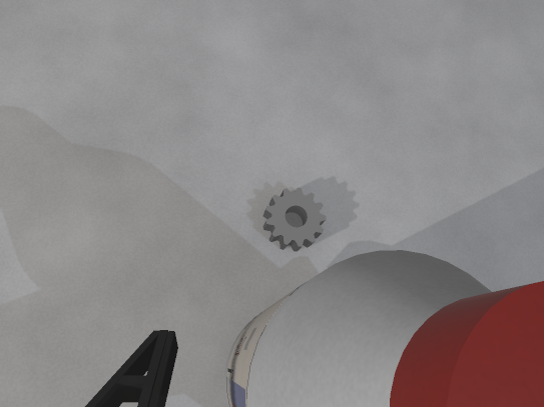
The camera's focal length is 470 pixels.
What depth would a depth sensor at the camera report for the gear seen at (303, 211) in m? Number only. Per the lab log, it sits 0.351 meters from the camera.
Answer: 0.351
